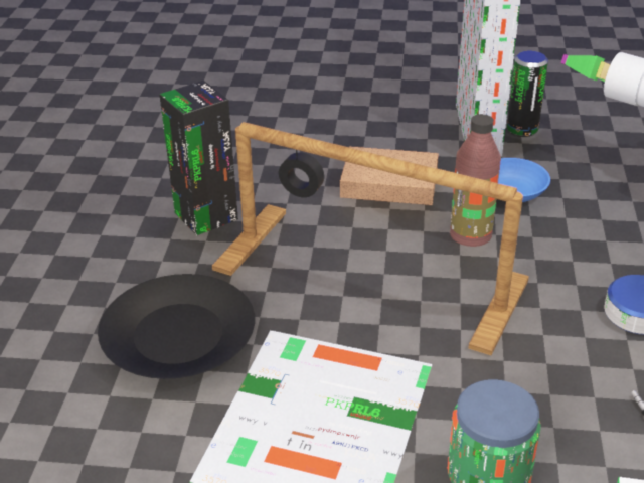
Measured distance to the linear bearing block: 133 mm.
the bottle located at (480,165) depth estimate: 1282 mm
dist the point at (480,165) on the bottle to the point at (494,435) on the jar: 446 mm
